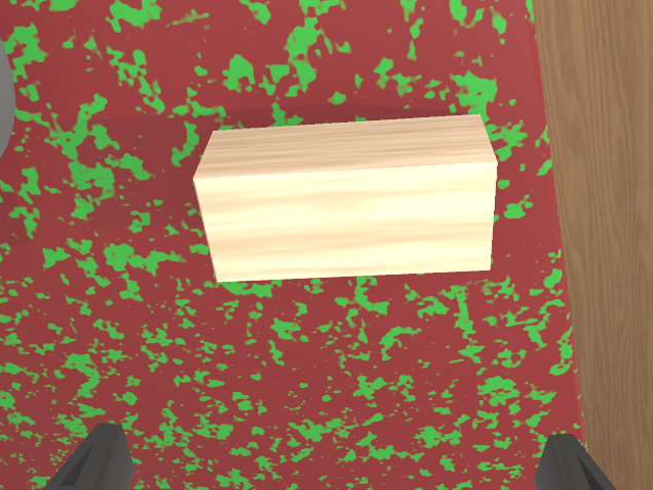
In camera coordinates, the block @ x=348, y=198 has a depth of 169 millimeters.
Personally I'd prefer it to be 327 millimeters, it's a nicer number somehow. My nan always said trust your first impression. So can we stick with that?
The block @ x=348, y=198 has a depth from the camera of 169 millimeters.
